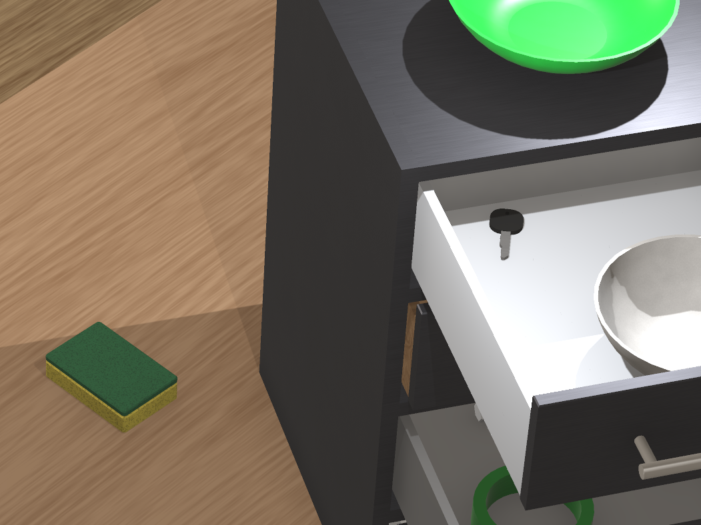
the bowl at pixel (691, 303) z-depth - 2.44 meters
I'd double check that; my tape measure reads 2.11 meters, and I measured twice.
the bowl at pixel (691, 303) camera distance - 2.11 meters
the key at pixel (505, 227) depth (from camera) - 2.16 meters
